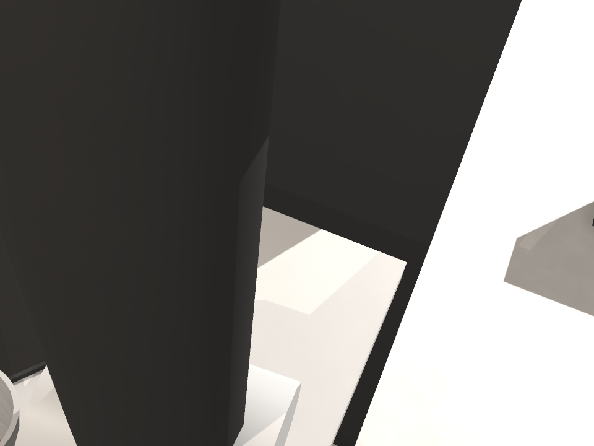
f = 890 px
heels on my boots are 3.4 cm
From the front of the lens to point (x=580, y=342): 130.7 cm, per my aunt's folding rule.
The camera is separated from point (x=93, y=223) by 18.1 cm.
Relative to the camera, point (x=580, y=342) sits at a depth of 130.7 cm.
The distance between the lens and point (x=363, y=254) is 63.5 cm.
